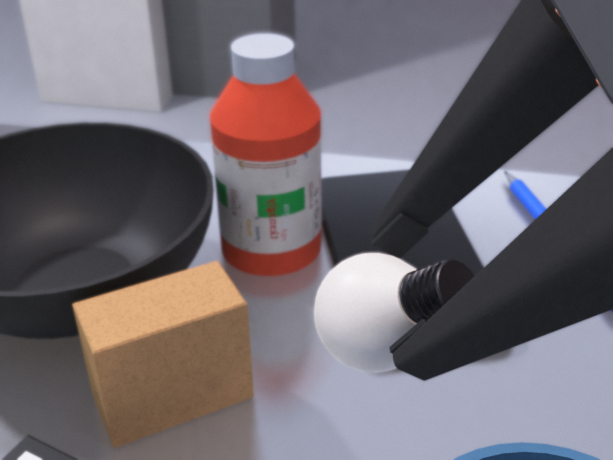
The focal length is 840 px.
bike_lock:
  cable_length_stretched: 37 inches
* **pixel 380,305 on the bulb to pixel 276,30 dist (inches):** 79.4
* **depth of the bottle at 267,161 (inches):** 15.9
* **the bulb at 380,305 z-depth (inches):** 9.9
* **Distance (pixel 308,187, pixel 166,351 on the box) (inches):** 5
